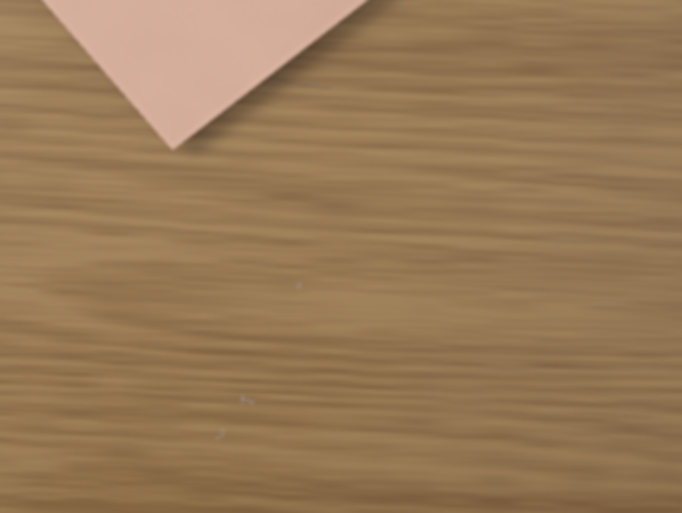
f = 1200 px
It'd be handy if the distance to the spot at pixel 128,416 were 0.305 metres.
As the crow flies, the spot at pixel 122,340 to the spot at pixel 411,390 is 0.098 metres.
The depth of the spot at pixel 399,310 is 0.39 metres.
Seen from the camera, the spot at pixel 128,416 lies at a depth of 0.409 metres.
